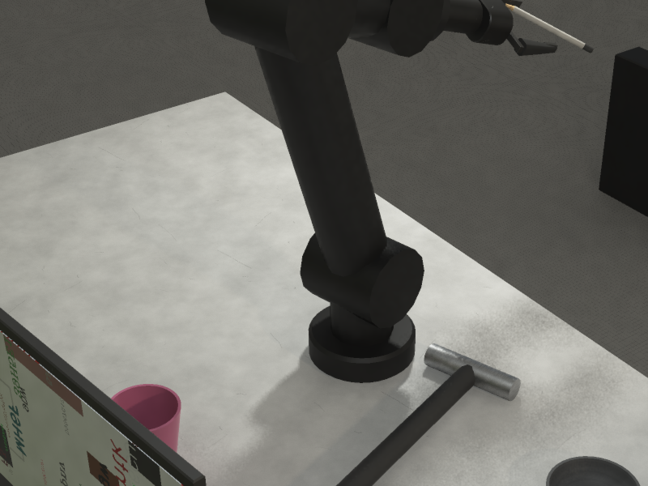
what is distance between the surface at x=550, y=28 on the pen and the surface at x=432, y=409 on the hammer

about 491 mm

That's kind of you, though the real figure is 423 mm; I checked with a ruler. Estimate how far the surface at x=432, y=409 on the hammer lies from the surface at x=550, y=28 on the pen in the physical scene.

423 mm

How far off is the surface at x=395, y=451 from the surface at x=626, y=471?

about 199 mm

